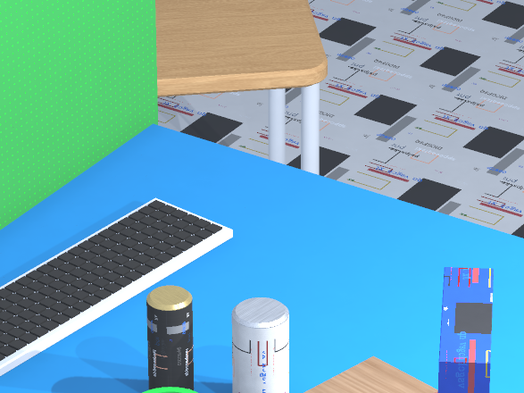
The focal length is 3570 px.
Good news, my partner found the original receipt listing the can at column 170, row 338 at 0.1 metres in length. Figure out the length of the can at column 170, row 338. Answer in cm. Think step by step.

Physical size ≈ 10.0 cm (from the question)
There's nothing to calculate: the length is 10.0 cm.
